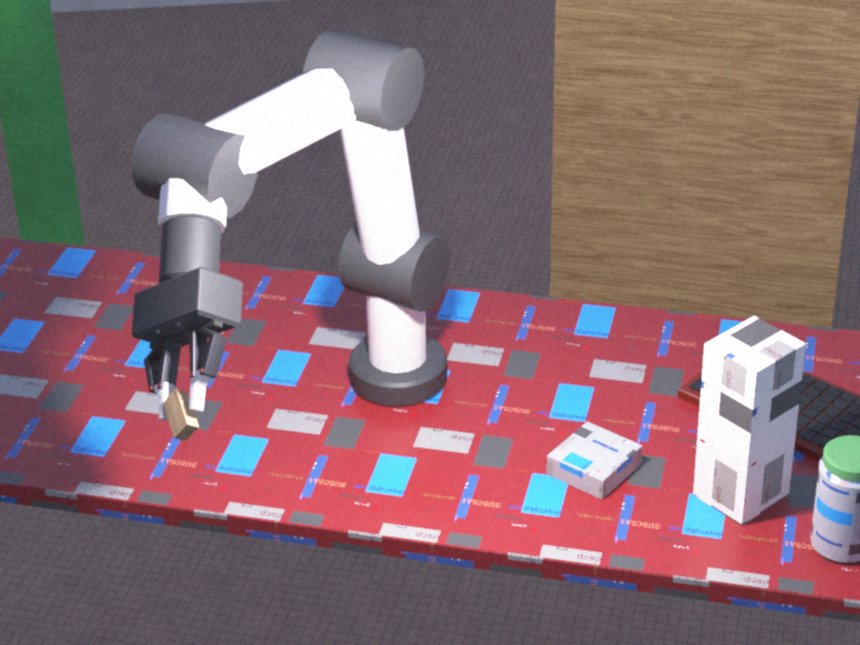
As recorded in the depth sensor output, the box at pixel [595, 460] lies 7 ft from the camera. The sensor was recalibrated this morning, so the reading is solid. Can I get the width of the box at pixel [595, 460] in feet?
0.3 ft
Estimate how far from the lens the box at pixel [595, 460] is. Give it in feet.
7 ft, going by the figure you gave.
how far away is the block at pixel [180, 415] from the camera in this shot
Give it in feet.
6.2 ft from the camera.
